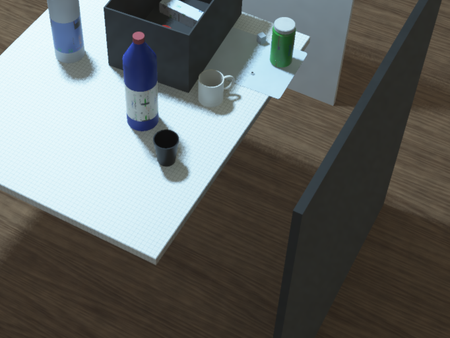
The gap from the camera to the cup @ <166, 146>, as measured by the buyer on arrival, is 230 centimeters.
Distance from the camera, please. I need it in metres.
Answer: 2.3 m.
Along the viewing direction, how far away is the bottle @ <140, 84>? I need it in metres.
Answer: 2.23 m.
